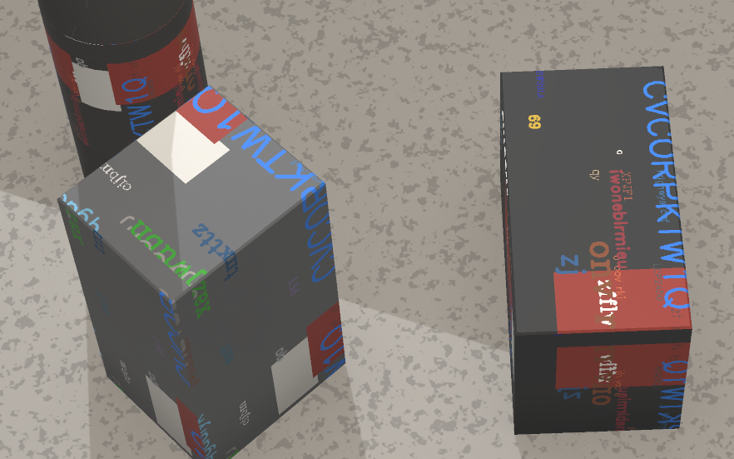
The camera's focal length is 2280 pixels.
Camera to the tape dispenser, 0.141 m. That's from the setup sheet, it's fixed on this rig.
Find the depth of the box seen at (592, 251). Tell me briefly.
I'd say 0.865 m.
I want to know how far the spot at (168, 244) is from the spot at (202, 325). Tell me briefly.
0.033 m or so.
